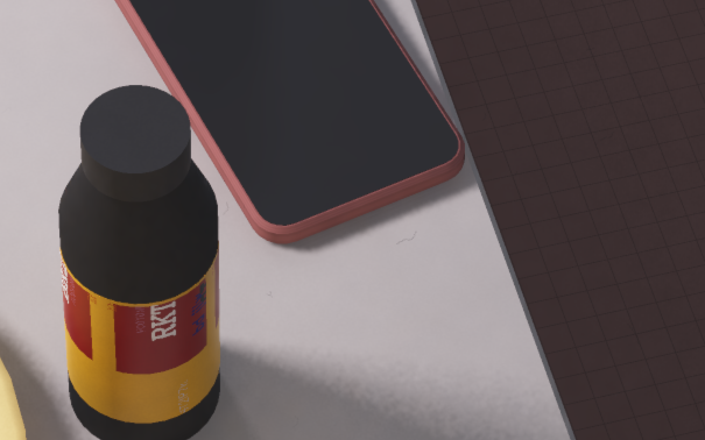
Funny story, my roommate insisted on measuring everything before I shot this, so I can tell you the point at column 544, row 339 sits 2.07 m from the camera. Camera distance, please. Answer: 2.07 m
